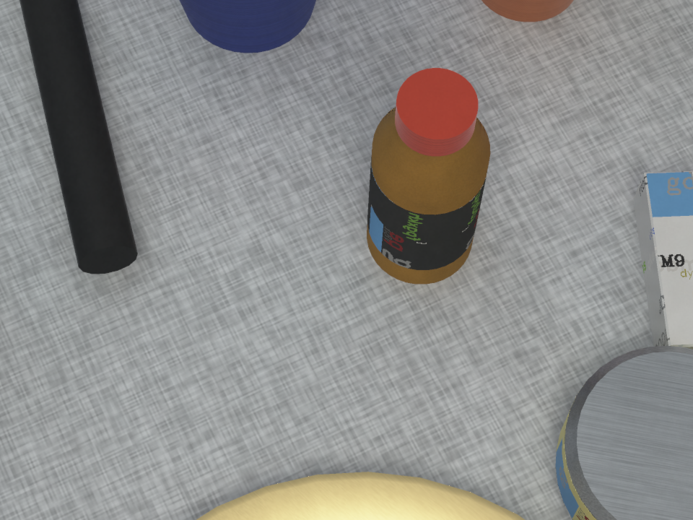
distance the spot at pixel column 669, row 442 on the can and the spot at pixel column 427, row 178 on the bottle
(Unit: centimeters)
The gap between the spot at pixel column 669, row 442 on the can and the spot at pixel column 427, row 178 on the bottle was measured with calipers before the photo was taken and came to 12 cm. It comes to 12 cm.
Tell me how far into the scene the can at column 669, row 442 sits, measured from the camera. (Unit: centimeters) The depth is 53 cm.
